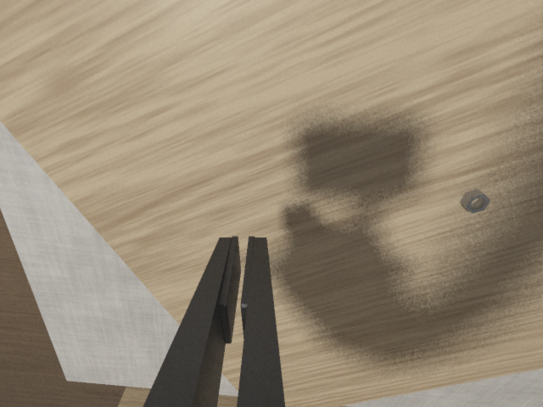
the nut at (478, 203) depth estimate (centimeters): 18
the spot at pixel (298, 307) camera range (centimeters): 24
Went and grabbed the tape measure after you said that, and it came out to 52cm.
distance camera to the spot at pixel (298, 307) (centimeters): 52
